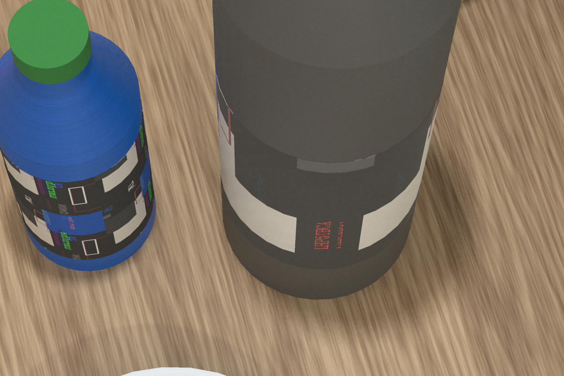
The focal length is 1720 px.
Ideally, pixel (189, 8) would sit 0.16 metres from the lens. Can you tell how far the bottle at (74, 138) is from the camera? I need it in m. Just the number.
0.667
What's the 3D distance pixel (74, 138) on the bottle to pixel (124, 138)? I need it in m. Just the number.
0.023
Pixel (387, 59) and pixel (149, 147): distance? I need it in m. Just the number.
0.261
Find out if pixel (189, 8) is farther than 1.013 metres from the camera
no
